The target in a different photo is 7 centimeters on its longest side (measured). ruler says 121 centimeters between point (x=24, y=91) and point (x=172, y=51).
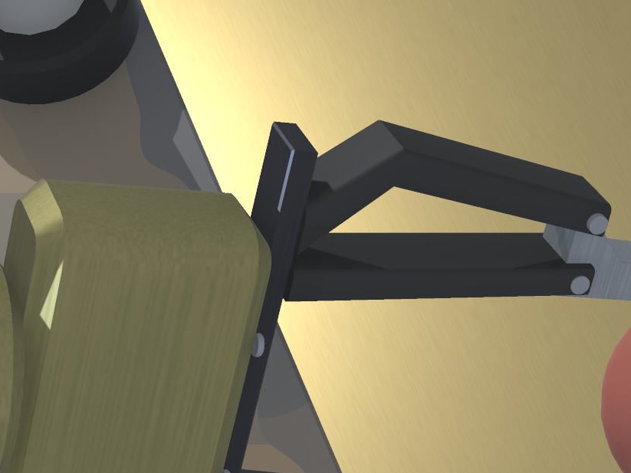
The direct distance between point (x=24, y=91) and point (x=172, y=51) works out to 121 centimeters.
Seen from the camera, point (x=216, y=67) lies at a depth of 248 centimeters.
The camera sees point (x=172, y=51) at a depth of 249 centimeters.
